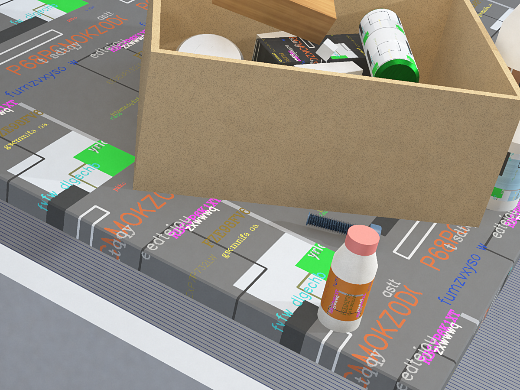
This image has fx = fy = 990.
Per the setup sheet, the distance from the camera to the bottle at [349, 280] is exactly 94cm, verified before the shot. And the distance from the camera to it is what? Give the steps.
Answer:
Depth ≈ 94.0 cm (given)
There's nothing to calculate: the depth is 94.0 cm.
